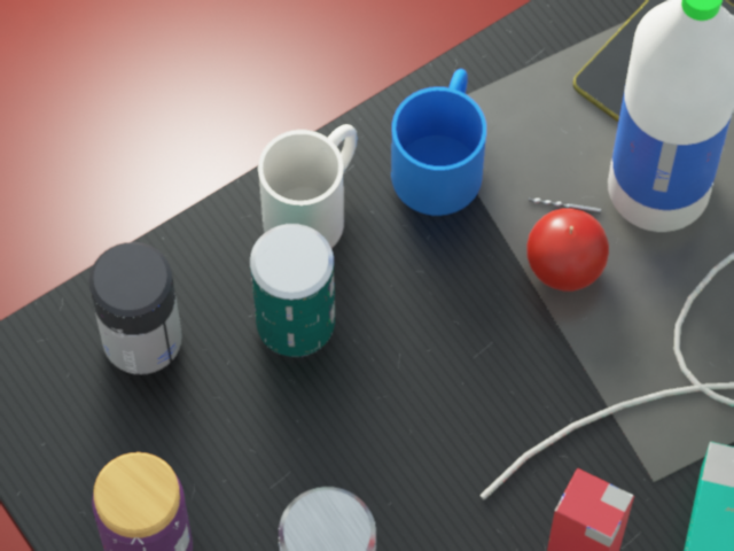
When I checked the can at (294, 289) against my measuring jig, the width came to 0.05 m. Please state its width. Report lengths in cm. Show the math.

Physical size ≈ 5.0 cm (your figure)
No estimate is needed, so the answer is 5.0 cm.
